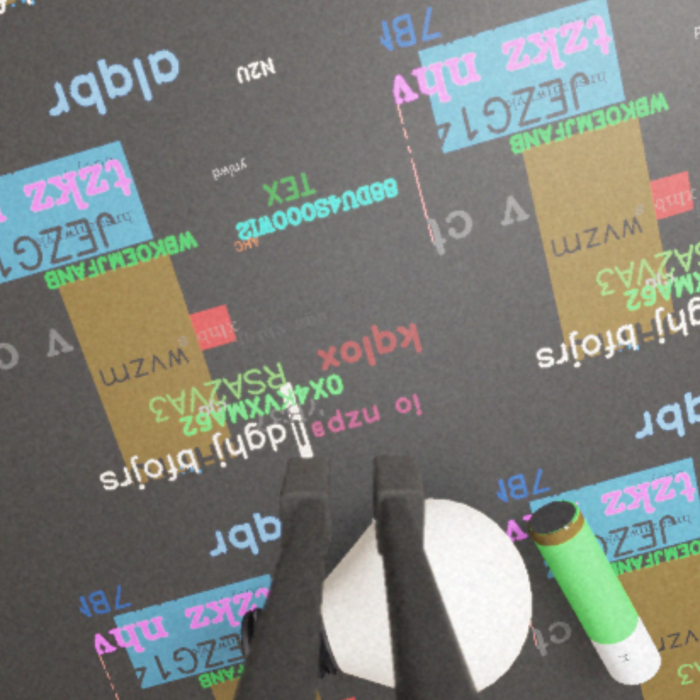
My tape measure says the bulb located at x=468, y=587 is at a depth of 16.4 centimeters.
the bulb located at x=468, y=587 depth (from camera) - 16.4 centimeters
